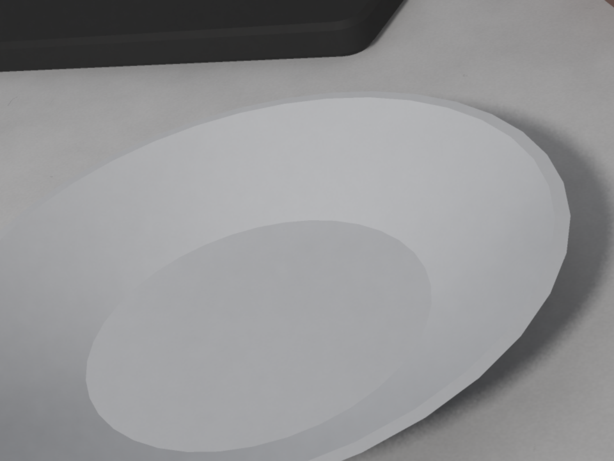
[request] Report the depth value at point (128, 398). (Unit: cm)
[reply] About 26cm
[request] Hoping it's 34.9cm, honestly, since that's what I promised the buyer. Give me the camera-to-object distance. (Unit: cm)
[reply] About 26cm
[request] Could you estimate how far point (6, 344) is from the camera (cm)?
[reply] About 27.2cm
